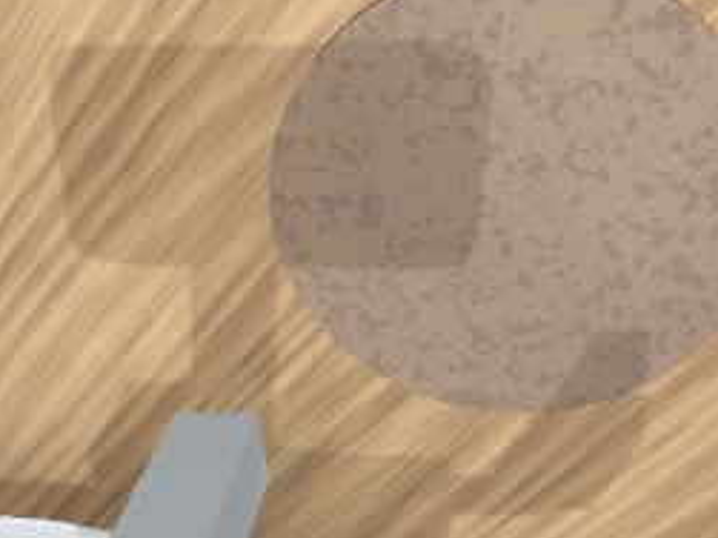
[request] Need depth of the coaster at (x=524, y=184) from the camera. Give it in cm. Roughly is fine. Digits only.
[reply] 13
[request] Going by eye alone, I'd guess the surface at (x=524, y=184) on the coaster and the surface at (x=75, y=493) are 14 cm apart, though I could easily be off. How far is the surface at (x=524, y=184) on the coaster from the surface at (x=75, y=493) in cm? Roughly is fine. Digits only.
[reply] 13
